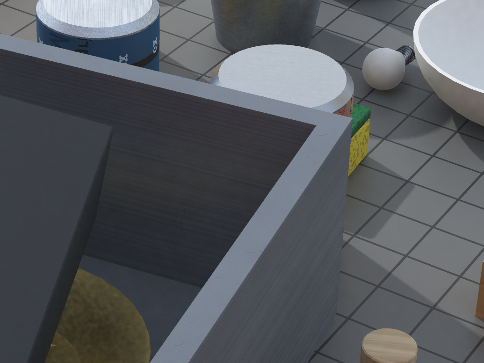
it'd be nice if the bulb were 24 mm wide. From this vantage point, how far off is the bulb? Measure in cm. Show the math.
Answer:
Physical size ≈ 2.7 cm
Endpoints: (362, 71), (405, 66)
Size in pixels = √((405 - 362)² + (71 - 66)²) = 43 px
Focal length ≈ 1680 px
Depth = focal length · physical size / size in pixels = 1680 · 2.7 / 43 = 105.5 cm
